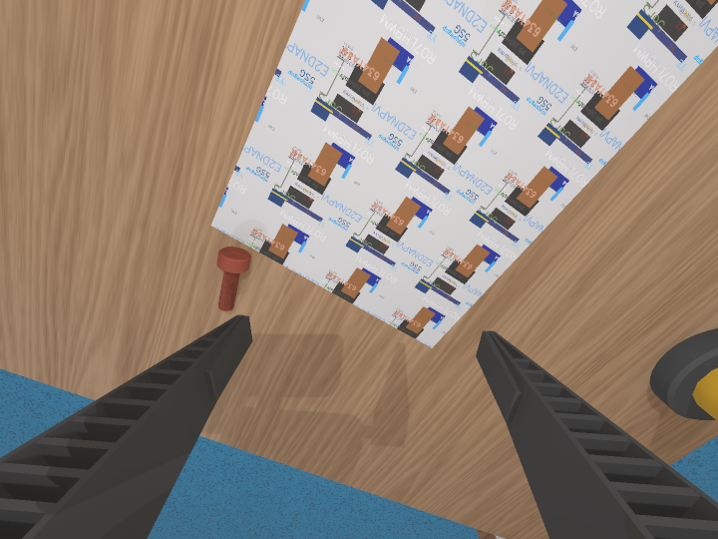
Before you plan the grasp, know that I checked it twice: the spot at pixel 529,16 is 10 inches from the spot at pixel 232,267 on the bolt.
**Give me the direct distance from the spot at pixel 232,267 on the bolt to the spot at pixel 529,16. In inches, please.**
10

